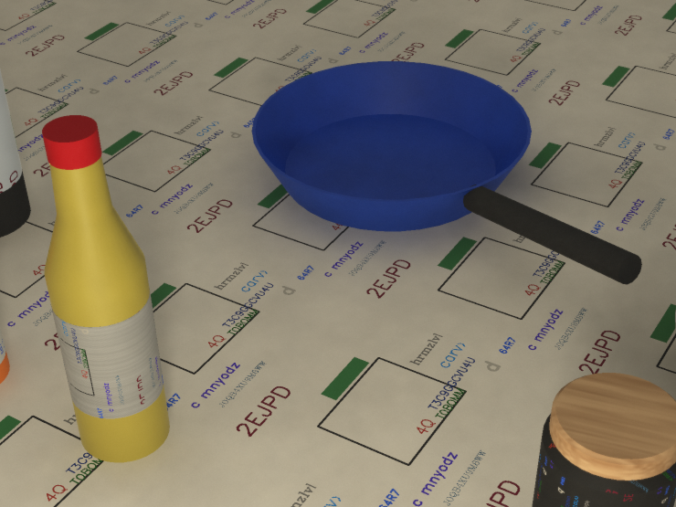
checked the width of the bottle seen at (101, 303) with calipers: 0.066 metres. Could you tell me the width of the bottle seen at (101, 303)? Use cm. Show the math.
Actual size = 6.6 cm (from the question)
No estimate is needed, so the answer is 6.6 cm.
